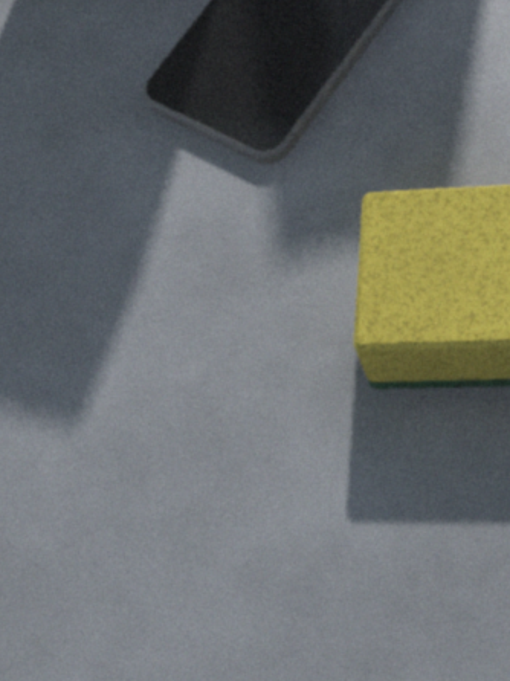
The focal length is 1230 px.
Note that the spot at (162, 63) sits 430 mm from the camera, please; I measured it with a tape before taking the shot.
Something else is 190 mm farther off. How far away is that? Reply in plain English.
Going by the figure you gave, it's 620 mm.
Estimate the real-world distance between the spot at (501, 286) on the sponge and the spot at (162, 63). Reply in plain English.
Straight line: 158 mm.
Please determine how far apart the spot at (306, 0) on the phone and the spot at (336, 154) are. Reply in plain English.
Straight line: 60 mm.
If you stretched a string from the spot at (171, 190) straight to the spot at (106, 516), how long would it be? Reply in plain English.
113 mm
